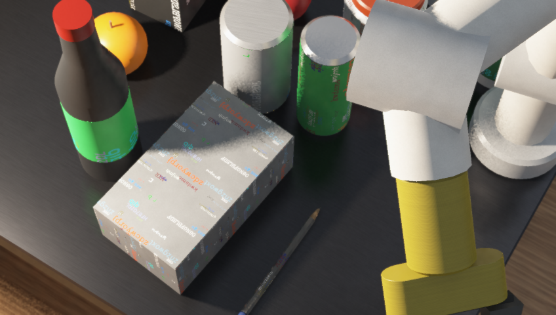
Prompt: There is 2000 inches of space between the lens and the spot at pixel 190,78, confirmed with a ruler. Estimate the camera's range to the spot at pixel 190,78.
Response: That 2000 inches doesn't fit this picture. I'd estimate 40.8 inches.

